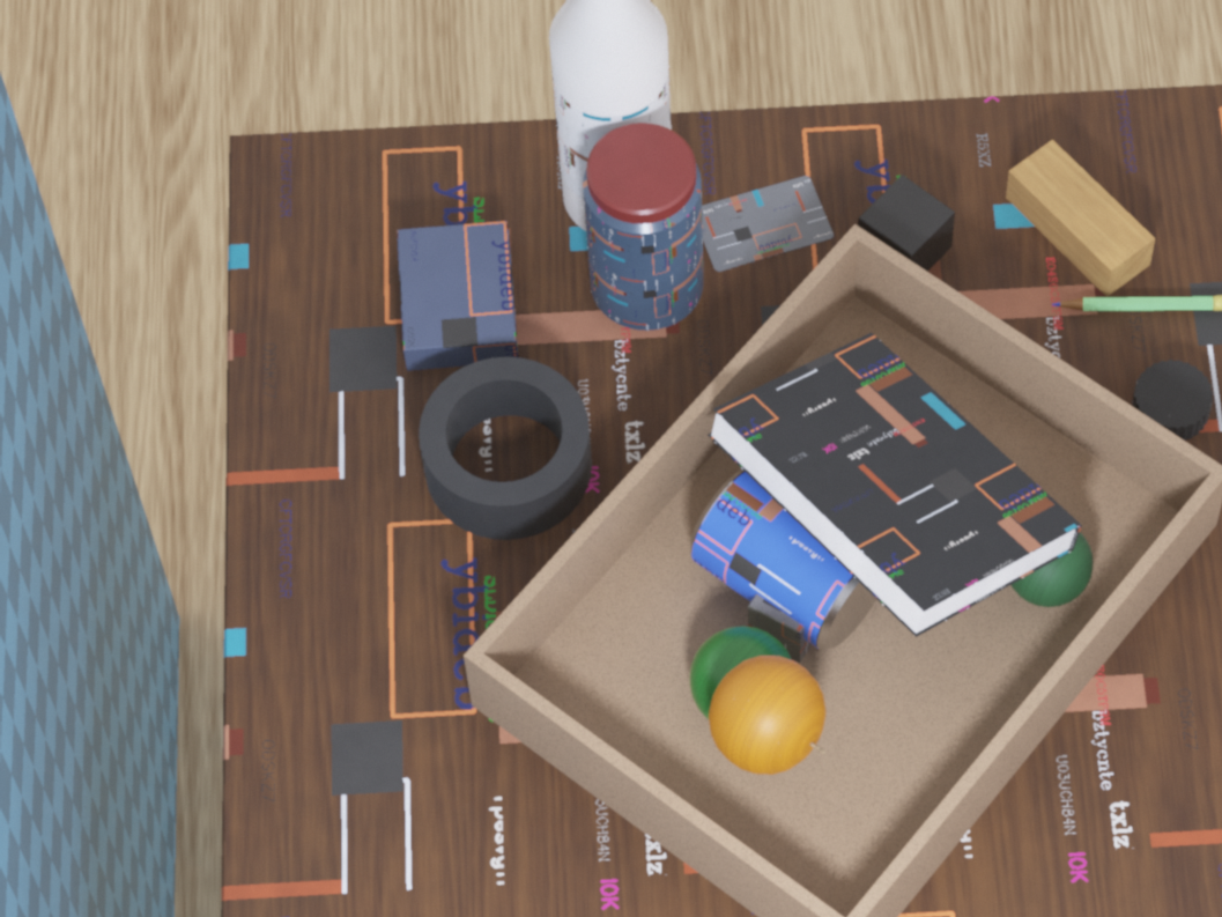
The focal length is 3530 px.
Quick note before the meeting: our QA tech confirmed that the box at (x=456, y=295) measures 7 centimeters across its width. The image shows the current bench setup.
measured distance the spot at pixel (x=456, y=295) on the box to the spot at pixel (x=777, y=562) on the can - 29 centimeters
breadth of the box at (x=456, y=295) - 7 centimeters
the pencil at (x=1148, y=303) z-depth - 222 centimeters
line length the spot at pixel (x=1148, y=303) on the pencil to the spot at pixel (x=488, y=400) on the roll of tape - 42 centimeters
